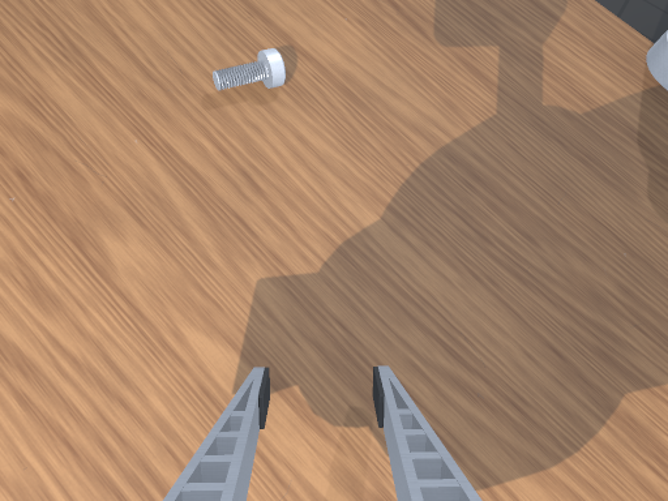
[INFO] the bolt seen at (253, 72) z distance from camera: 20.6 cm
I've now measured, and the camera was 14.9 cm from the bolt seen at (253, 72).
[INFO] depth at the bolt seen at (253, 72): 14.9 cm
